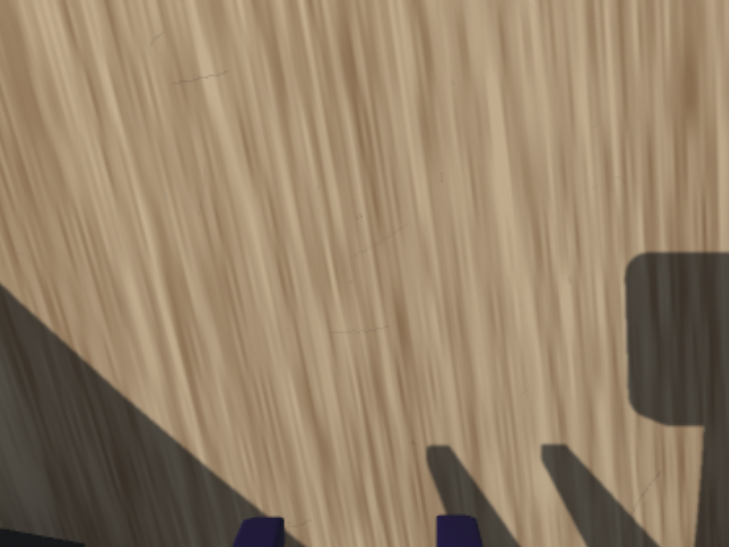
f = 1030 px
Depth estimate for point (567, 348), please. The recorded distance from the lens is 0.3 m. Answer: 0.3 m
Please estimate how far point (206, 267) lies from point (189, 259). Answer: Approximately 0.005 m
